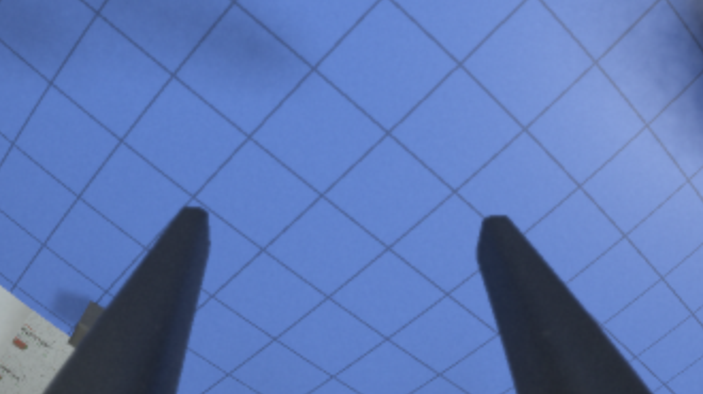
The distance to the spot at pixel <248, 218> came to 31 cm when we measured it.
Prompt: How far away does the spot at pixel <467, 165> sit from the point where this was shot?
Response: 29 cm.

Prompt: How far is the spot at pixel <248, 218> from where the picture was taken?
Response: That's 31 cm.

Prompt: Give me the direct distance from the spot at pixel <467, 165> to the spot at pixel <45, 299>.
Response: I get 27 cm.

